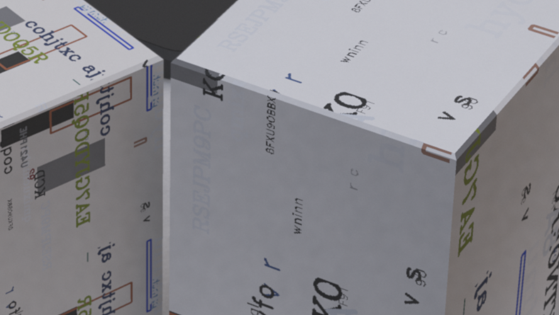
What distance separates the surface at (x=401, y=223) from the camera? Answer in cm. I'd estimate 56 centimeters.
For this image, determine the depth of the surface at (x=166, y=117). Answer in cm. About 68.9 centimeters.
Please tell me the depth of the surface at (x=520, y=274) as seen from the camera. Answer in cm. Somewhere near 60 centimeters.
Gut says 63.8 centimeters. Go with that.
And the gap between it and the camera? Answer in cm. 60 centimeters, roughly.
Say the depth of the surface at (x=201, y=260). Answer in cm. Looks like 59.2 centimeters.
